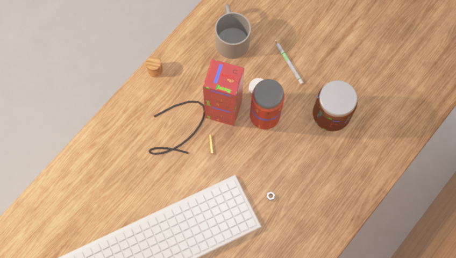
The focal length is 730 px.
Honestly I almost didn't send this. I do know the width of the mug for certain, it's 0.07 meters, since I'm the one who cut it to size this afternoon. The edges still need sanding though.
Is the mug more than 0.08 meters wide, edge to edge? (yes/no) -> No
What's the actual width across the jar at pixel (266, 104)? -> Roughly 0.06 meters
